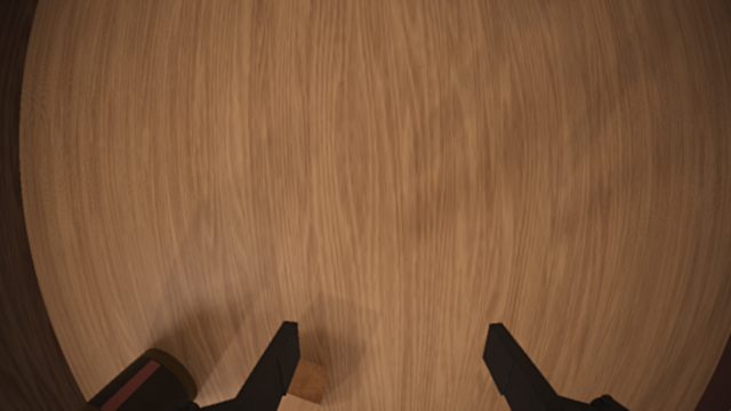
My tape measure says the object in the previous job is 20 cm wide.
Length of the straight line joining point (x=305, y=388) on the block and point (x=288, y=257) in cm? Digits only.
8.6
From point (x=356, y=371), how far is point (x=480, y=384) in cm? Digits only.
9.4
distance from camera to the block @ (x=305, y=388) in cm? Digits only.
17
